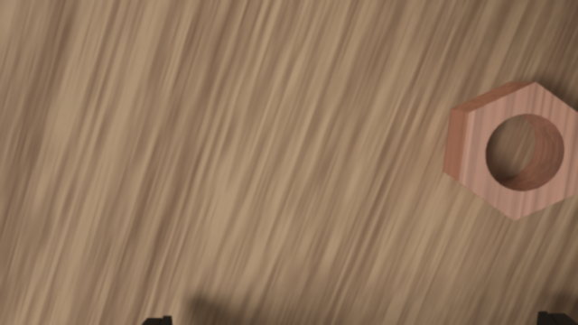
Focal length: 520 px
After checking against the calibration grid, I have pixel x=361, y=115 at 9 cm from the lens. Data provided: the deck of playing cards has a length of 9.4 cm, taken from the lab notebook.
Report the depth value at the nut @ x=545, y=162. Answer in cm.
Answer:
8.5 cm from the camera.
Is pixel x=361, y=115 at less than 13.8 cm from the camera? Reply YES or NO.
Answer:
YES
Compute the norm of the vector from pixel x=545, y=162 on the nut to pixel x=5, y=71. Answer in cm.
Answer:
It comes to 9.2 cm.
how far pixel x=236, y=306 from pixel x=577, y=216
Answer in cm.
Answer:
6.3 cm
